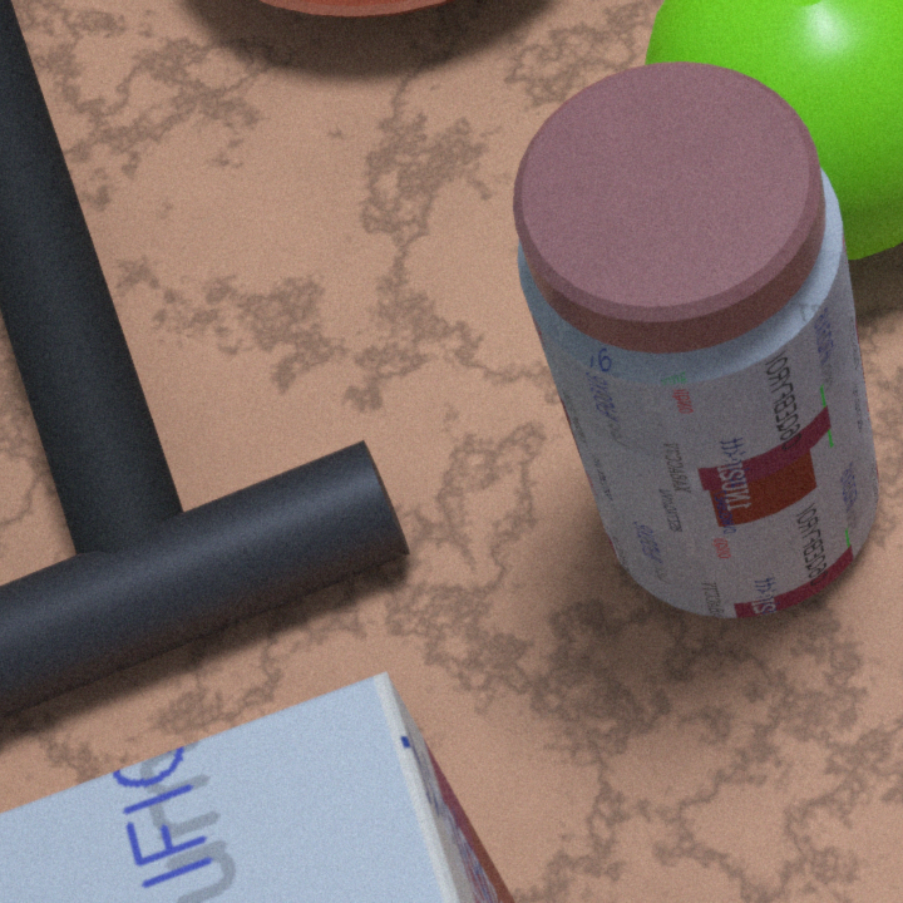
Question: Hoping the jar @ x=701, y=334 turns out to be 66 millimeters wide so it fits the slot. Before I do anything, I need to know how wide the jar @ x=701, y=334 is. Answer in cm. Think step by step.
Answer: Depth ~ 51.7 cm
Edges: (557, 390), (851, 288)
Size in pixels = sqrt((851 - 557)**2 + (390 - 288)**2) = 311 px
Focal length ~ 2750 px
True size = depth * size in pixels / focal length = 51.7 * 311 / 2750 = 5.8 cm
